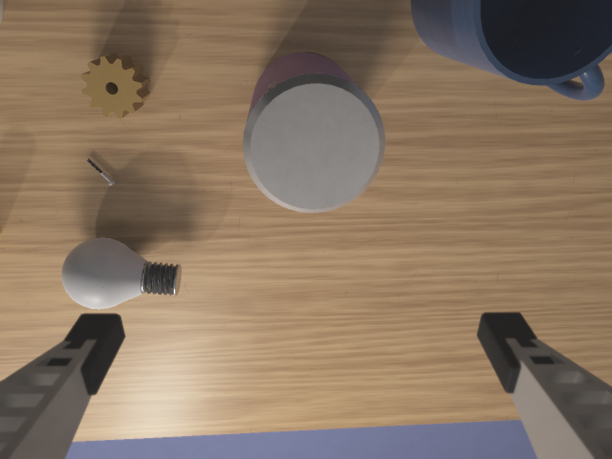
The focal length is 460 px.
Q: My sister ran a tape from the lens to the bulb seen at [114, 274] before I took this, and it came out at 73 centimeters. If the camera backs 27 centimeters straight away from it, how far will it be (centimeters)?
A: 100 centimeters
